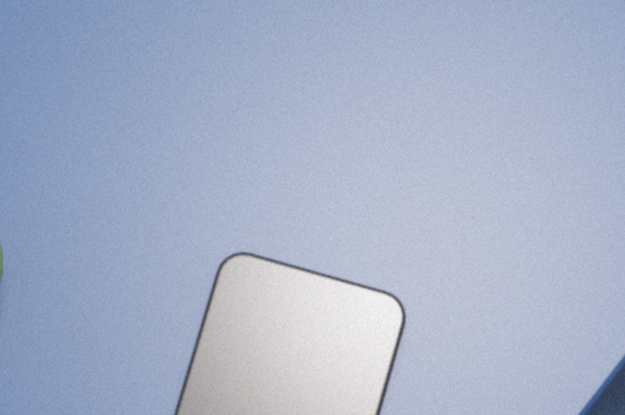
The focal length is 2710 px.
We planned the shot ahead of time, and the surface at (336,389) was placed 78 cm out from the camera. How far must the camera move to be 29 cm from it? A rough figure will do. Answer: It works out to 49 cm.
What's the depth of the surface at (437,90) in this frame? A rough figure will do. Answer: The camera is 80 cm from the surface at (437,90).
